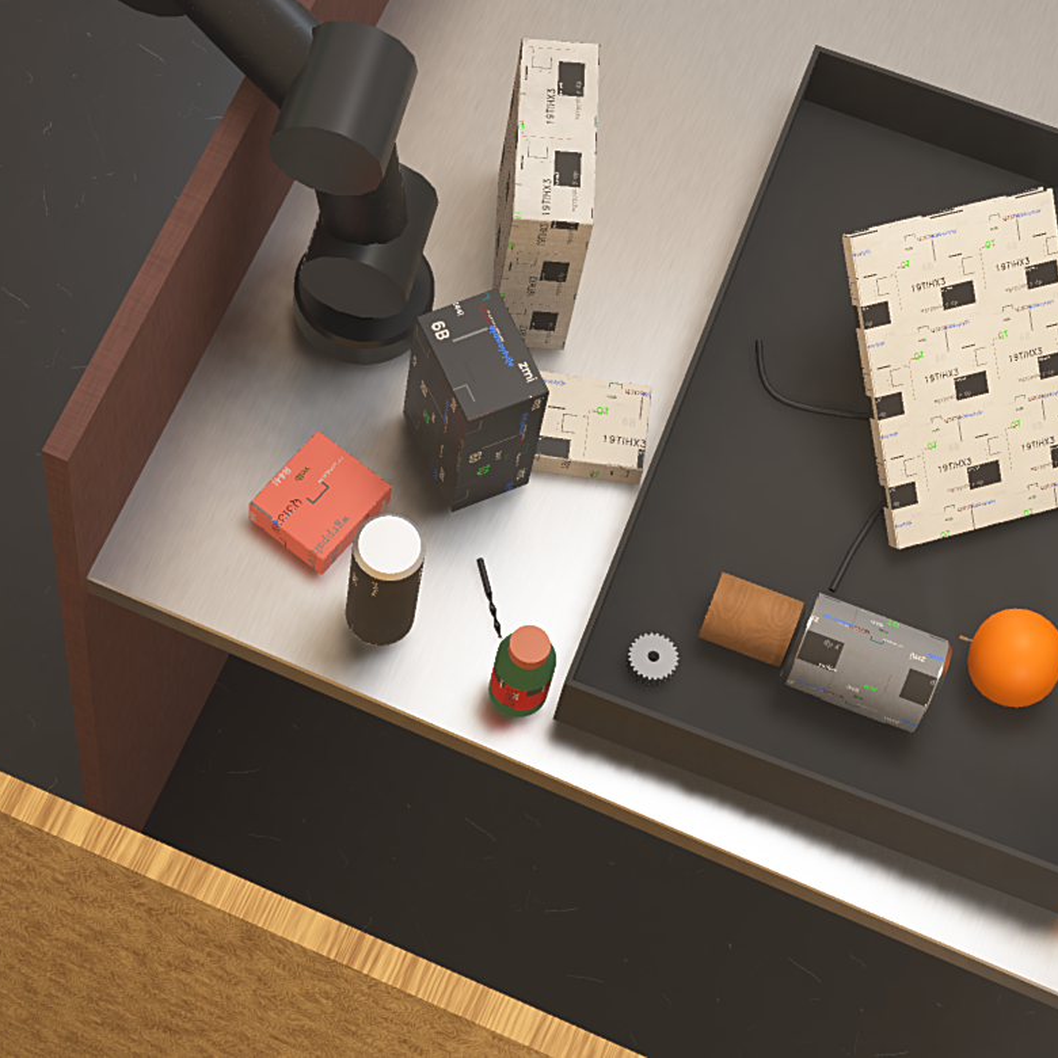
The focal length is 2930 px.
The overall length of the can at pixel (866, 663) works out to 0.11 m.
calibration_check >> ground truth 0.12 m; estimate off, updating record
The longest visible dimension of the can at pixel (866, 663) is 0.12 m.
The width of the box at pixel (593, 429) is 0.09 m.
